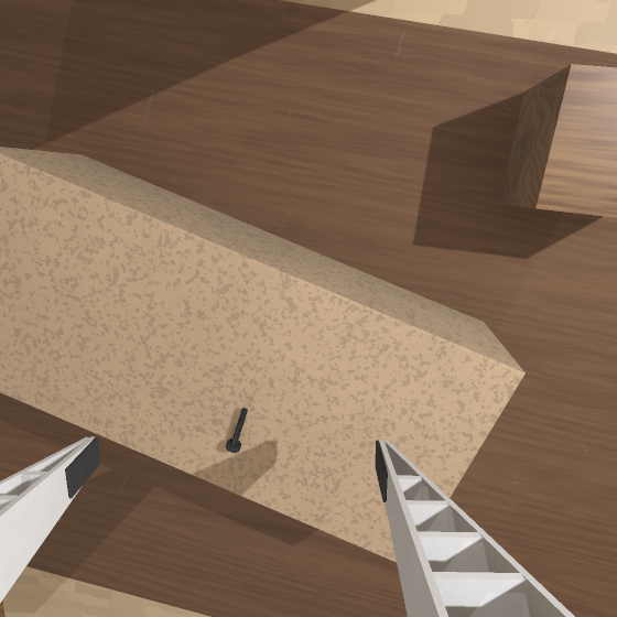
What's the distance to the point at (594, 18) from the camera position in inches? 8.4
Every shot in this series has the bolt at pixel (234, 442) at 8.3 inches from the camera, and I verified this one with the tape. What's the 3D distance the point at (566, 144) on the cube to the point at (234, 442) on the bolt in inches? 7.6
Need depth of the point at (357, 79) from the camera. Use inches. 9.2
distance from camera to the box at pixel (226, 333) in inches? 7.9
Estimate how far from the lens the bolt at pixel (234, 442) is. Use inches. 8.3
